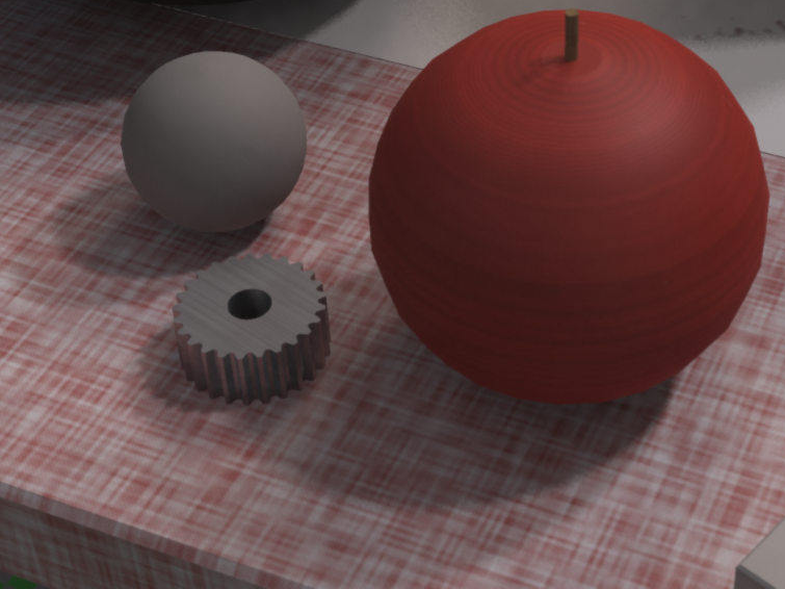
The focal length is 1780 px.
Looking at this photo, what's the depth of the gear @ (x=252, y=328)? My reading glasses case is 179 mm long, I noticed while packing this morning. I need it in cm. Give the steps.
Actual span ≈ 3.0 cm
Edges: (175, 337), (327, 320)
Span in pixels = √((327 − 175)² + (337 − 320)²) = 153 px
Depth = focal length × actual span / span in pixels = 1780 × 3.0 / 153 = 34.9 cm
